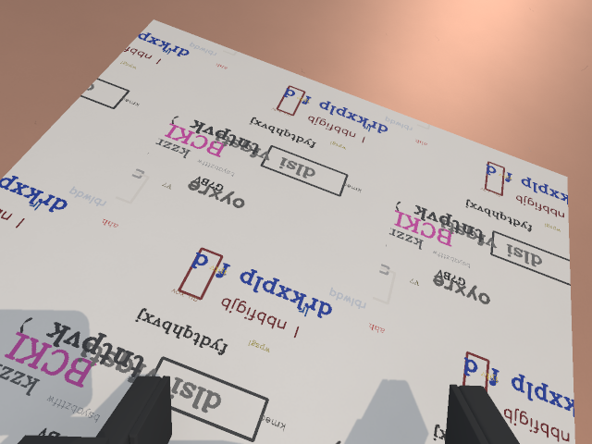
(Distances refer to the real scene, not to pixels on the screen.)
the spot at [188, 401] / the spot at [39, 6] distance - 194 mm
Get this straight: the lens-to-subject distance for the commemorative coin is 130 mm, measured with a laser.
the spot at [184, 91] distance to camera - 219 mm
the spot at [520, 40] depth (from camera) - 302 mm
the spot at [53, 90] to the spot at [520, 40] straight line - 258 mm
